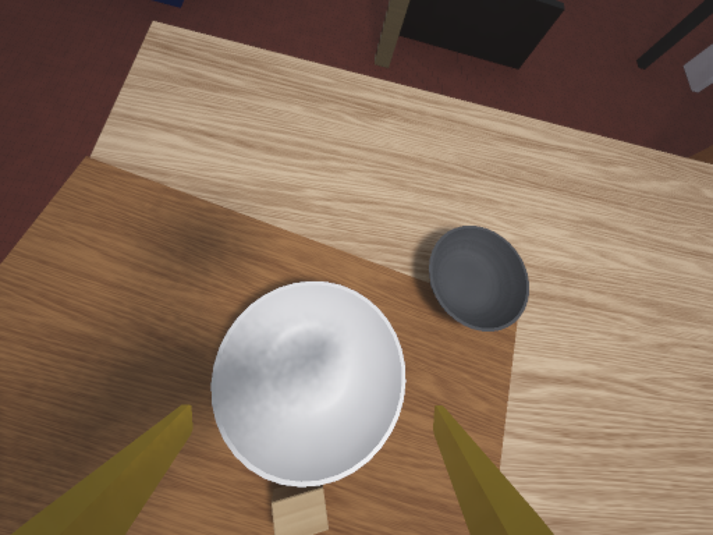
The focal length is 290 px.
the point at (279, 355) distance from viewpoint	24.1 cm
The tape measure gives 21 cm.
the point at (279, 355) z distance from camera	21 cm
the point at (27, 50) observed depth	106.4 cm
